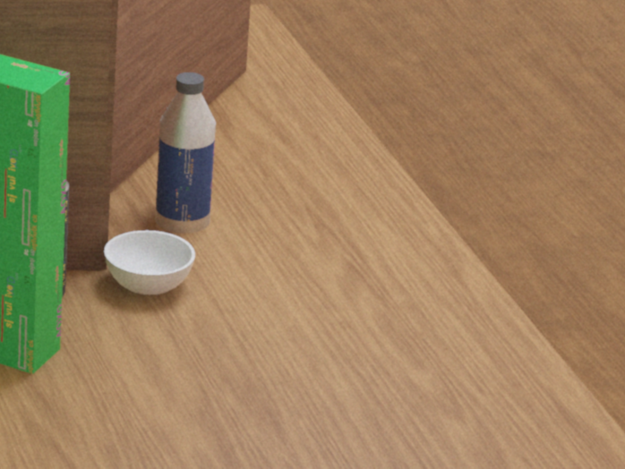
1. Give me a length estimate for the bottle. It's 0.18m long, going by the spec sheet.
0.18m
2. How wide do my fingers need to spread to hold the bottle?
about 0.06m
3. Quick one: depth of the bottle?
about 3m
